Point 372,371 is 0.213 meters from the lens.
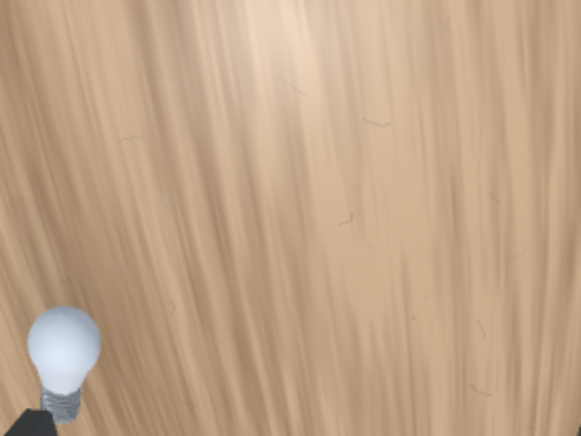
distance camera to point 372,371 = 0.213 meters
